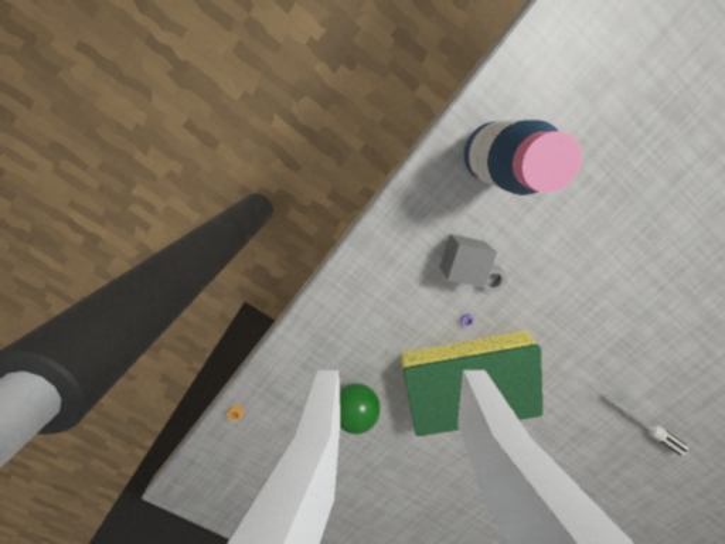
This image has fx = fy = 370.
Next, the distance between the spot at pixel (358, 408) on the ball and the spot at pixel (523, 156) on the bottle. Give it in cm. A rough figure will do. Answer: The vector from the spot at pixel (358, 408) on the ball to the spot at pixel (523, 156) on the bottle has a length of 23cm.
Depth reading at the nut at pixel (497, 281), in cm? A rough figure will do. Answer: The distance between the lens and the nut at pixel (497, 281) is 31cm.
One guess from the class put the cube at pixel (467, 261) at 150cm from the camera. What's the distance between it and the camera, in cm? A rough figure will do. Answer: The distance between the lens and the cube at pixel (467, 261) is 27cm.
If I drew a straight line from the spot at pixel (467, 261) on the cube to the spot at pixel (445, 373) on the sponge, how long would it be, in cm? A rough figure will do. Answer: As the crow flies, the spot at pixel (467, 261) on the cube to the spot at pixel (445, 373) on the sponge is 10cm.
